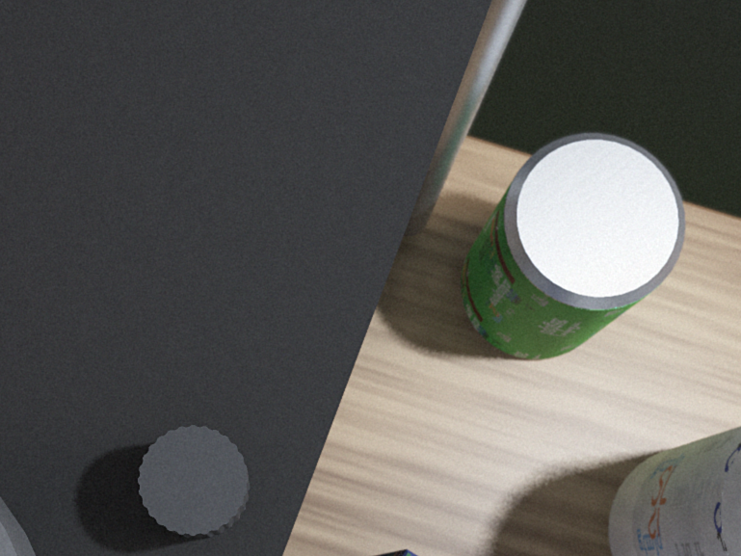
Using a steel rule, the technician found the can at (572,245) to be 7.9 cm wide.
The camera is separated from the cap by 36 cm.
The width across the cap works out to 2.9 cm.
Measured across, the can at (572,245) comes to 7.9 cm.
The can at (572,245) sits 61 cm from the camera.
